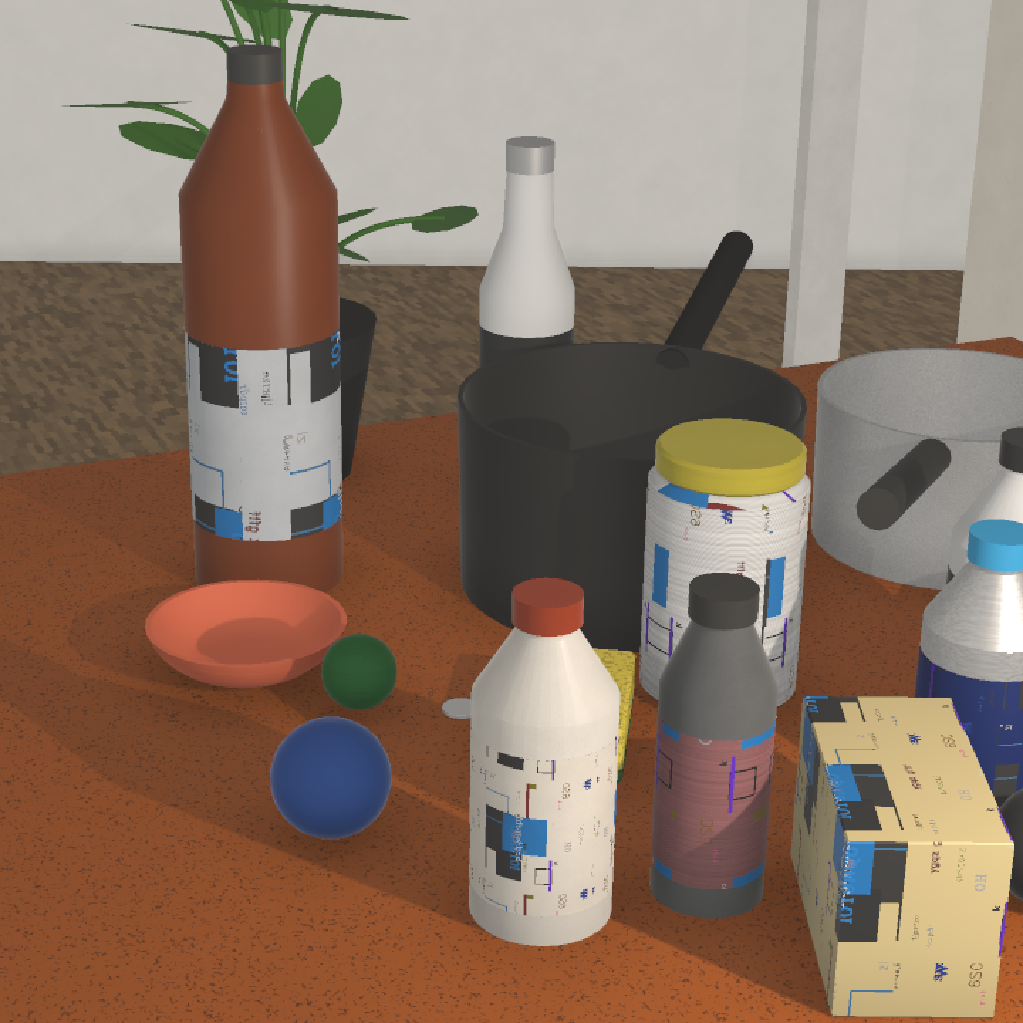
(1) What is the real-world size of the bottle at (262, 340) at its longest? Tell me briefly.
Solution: Roughly 300 millimetres at its longest.
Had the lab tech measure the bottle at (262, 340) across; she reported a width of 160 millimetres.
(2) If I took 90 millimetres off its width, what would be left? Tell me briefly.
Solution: That comes to 70 millimetres.
